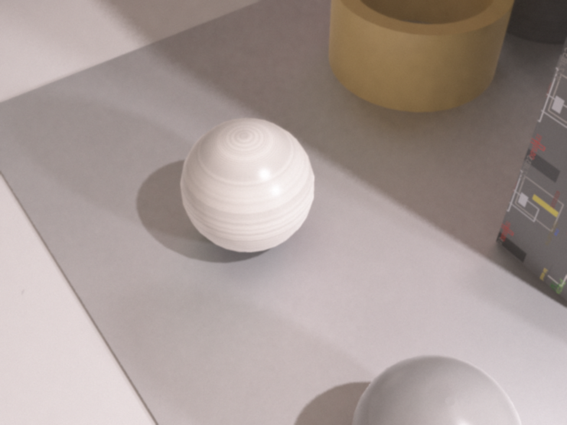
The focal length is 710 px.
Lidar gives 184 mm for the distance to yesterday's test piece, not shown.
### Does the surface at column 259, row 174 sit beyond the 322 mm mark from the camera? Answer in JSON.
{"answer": false}

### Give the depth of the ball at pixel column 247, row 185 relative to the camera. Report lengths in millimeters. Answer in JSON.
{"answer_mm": 276}

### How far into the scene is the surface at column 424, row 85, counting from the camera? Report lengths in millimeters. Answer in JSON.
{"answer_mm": 365}

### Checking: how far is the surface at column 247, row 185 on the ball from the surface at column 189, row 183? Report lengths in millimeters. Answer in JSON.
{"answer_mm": 26}

